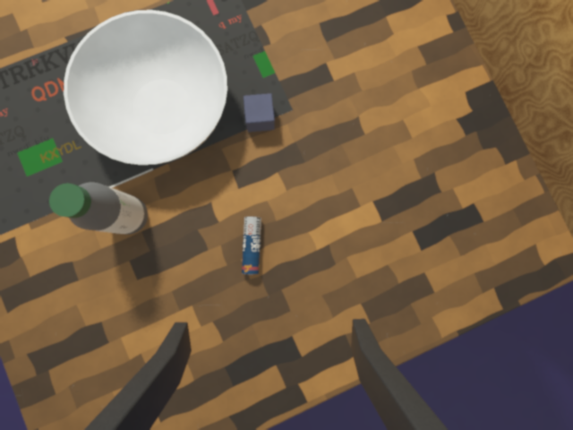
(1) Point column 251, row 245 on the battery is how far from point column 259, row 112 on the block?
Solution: 6.4 in
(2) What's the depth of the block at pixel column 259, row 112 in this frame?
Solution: 17.4 in
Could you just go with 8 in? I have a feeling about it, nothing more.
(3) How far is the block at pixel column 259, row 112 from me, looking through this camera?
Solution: 17.4 in
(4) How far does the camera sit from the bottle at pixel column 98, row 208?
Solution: 13.6 in
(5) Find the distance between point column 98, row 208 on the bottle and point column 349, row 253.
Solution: 11.5 in
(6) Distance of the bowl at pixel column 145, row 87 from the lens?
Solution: 18.5 in
